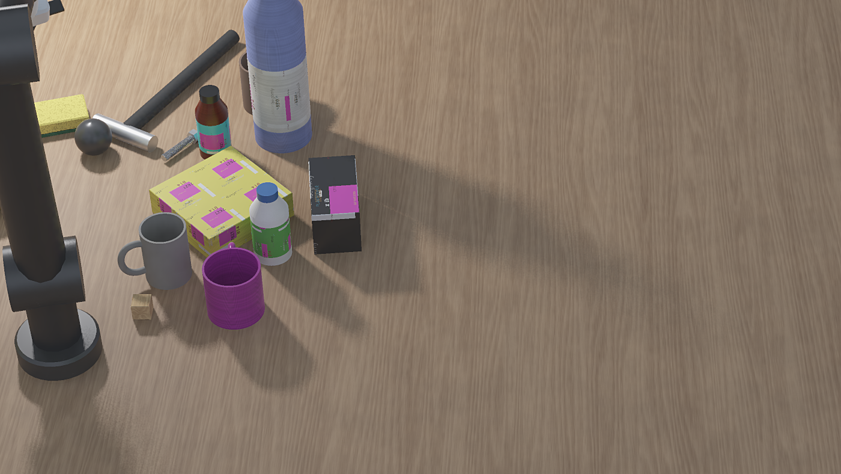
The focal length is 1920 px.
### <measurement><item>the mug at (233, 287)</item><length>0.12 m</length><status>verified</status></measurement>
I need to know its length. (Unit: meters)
I'll go with the given 0.12 m.

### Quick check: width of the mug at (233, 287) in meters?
0.08 m wide.

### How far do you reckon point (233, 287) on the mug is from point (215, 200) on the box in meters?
Straight line: 0.23 m.

